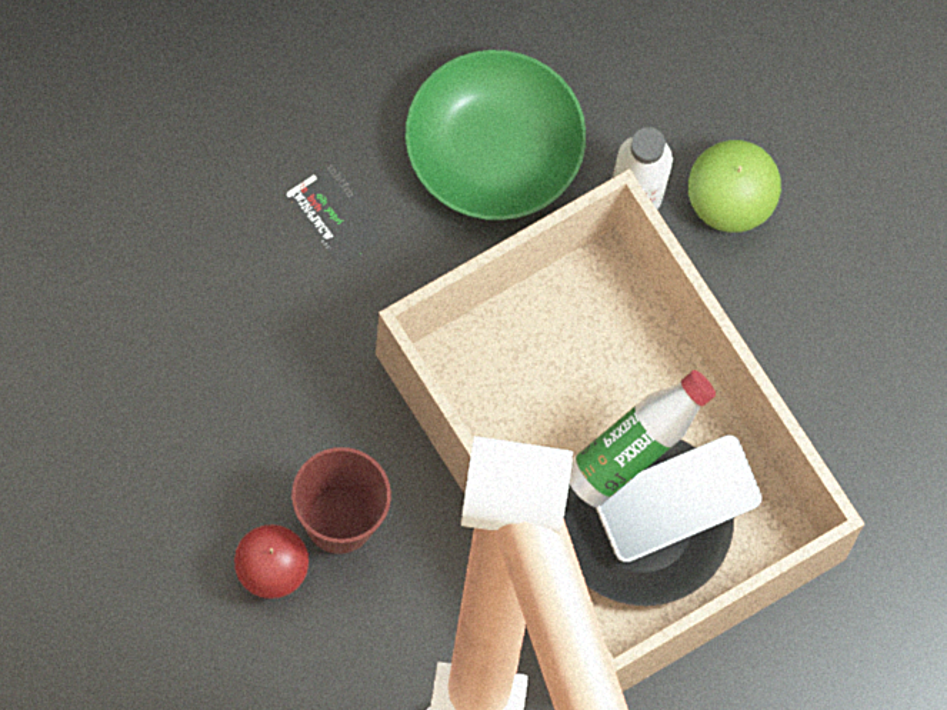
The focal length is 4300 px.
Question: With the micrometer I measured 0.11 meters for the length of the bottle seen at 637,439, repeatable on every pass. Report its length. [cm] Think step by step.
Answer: Actual size = 11.0 cm (as stated)
There's nothing to calculate: the length is 11.0 cm.
